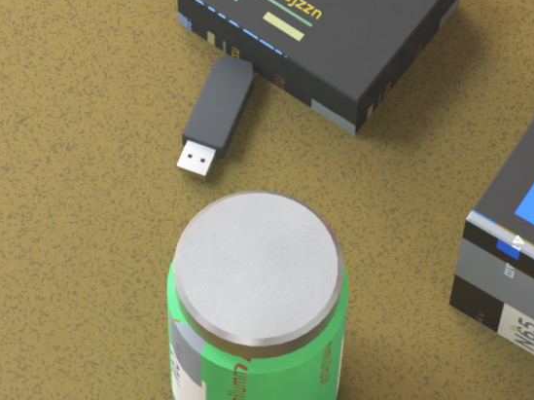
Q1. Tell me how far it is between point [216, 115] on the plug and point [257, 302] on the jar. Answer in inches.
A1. 6.1 inches

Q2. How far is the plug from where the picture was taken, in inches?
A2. 38.5 inches

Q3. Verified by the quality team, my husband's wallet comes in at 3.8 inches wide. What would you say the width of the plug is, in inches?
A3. 0.7 inches

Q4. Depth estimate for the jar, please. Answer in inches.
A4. 32.8 inches

